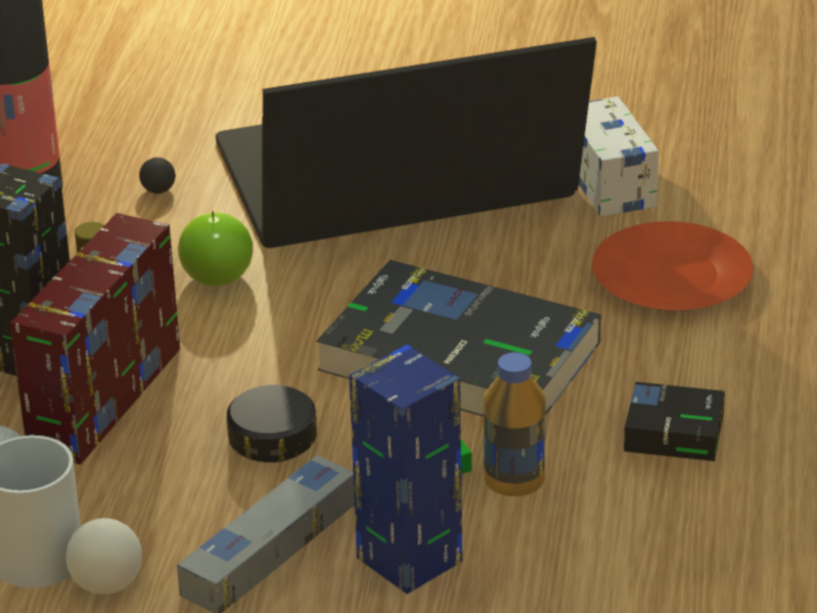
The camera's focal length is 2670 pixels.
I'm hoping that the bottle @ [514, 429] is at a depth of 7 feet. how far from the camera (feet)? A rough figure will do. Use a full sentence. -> Along the camera's viewing axis, the bottle @ [514, 429] is 8 feet out.
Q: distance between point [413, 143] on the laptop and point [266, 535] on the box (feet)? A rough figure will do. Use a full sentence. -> The segment joining point [413, 143] on the laptop and point [266, 535] on the box has a length of 2 feet.
